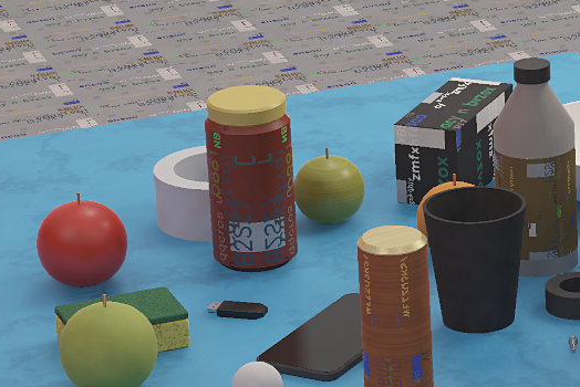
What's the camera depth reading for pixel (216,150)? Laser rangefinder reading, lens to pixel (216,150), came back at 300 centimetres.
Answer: It's 300 centimetres away.
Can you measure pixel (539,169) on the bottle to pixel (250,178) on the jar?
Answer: 24 centimetres
